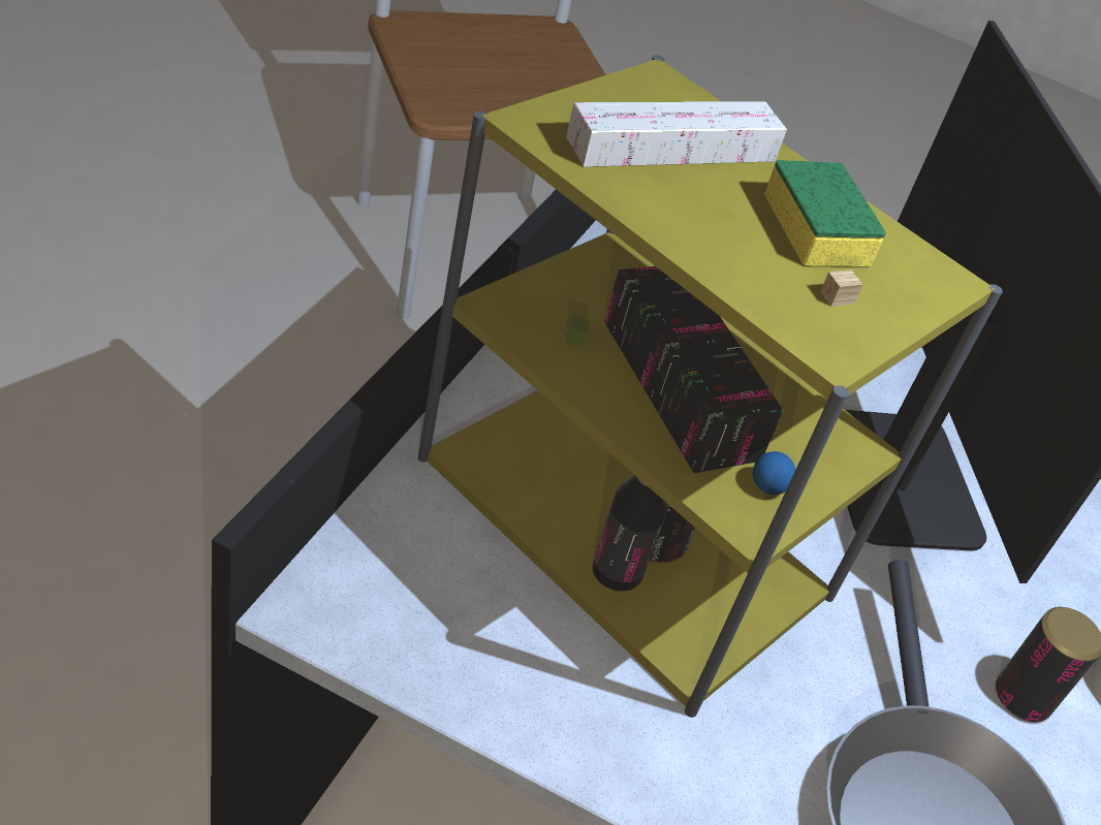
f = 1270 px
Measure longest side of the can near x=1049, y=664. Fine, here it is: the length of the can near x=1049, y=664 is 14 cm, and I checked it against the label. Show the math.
True size ≈ 14.0 cm (as stated)
No estimate is needed, so the answer is 14.0 cm.
